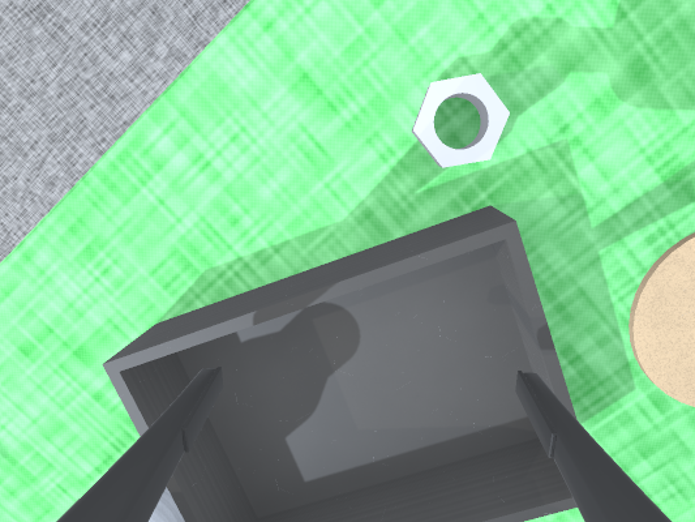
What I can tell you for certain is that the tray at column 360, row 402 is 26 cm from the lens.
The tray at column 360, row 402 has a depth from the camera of 26 cm.
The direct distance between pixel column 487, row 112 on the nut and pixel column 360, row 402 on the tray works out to 16 cm.
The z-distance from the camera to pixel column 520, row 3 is 21 cm.
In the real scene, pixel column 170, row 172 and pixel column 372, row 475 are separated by 20 cm, point to point.
